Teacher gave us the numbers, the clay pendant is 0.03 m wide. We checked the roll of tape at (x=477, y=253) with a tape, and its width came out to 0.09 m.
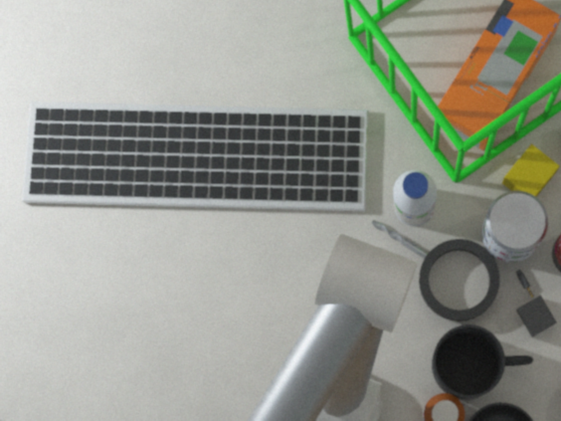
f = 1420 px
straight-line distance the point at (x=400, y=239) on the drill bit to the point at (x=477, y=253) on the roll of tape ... 0.09 m
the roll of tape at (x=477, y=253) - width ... 0.09 m
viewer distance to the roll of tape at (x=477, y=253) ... 1.59 m
